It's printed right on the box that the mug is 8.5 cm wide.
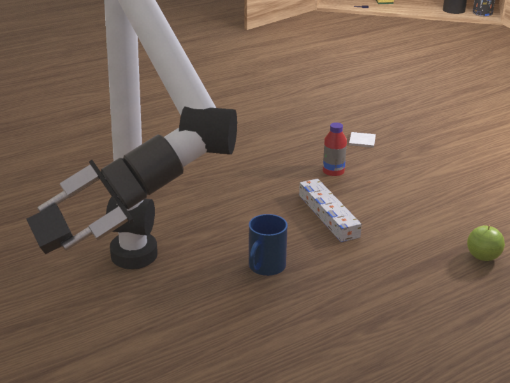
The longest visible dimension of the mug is 14.1 cm.
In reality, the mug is 8.5 cm wide.
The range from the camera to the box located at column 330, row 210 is 194 cm.
